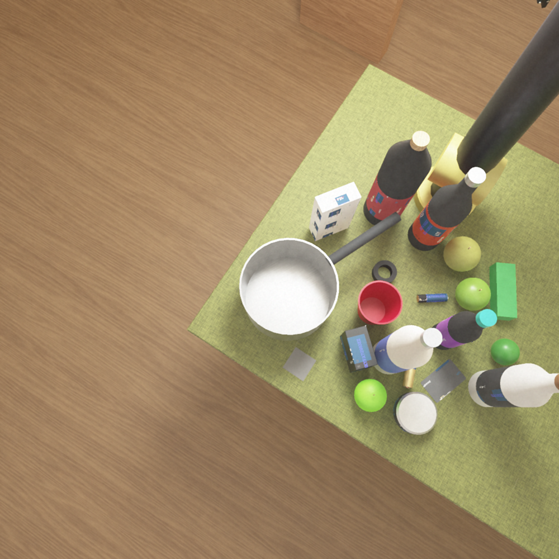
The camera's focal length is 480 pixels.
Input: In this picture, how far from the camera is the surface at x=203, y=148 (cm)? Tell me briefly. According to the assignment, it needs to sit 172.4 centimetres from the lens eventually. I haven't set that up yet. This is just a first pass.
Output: Relative to the camera, the surface at x=203, y=148 sits at a depth of 186.4 centimetres.
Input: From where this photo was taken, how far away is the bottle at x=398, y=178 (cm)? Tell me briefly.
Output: The z-distance from the camera to the bottle at x=398, y=178 is 89.1 centimetres.
